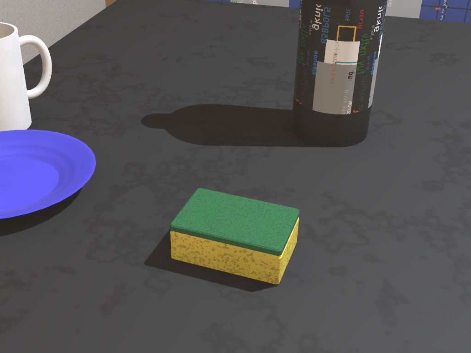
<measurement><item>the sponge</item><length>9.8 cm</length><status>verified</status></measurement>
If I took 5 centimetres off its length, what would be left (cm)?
4.8 centimetres.
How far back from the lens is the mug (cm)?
61.8 centimetres.
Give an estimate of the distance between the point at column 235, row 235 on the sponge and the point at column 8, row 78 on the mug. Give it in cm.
32.3 centimetres.
